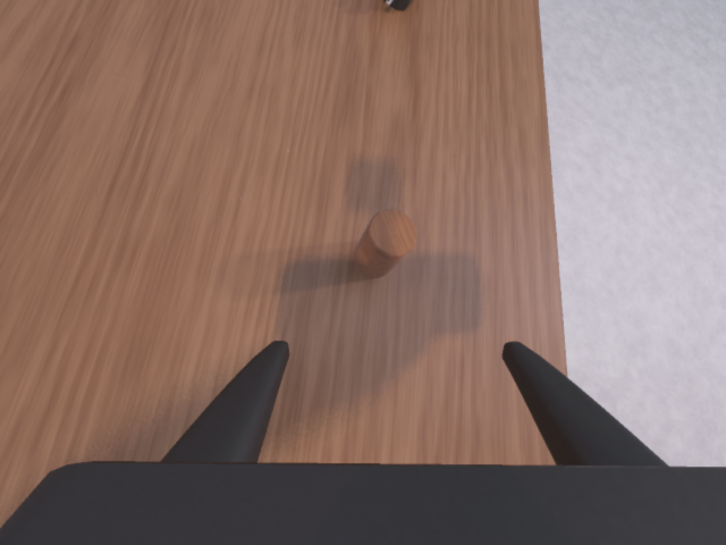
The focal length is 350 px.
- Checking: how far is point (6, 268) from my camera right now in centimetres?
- Roughly 21.6cm from the viewpoint.
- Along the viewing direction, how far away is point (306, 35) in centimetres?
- Roughly 32.2cm from the viewpoint.
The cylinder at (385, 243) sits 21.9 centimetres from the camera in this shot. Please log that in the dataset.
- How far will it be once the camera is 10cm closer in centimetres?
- Going by the figure you gave, it's 11.9cm.
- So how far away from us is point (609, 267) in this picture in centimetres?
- 135.3cm from the camera.
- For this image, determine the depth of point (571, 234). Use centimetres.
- It's 135.9cm away.
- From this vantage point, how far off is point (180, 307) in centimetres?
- 23.1cm from the camera.
